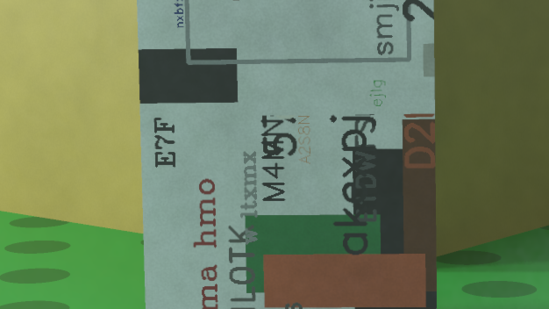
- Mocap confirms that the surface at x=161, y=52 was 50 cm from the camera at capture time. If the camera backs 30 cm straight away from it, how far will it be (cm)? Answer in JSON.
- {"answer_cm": 80}
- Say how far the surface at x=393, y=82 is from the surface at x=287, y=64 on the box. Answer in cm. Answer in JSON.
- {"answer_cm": 2.9}
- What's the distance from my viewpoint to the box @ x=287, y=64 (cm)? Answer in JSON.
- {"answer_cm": 49.8}
